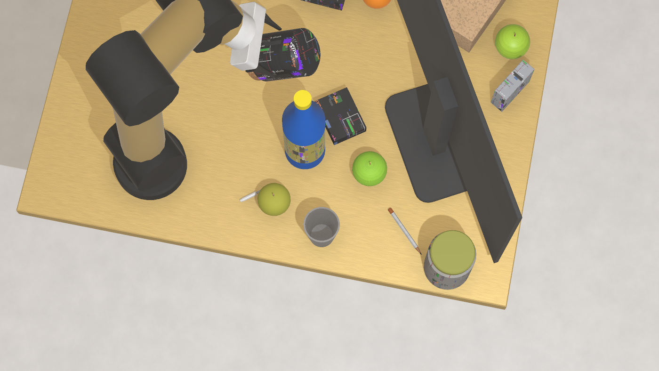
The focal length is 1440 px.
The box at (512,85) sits 266 centimeters from the camera.
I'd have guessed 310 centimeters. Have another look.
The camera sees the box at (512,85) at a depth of 266 centimeters.
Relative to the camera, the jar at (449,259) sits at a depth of 251 centimeters.
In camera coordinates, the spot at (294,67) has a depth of 256 centimeters.
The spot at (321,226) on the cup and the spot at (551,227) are 91 centimeters apart.
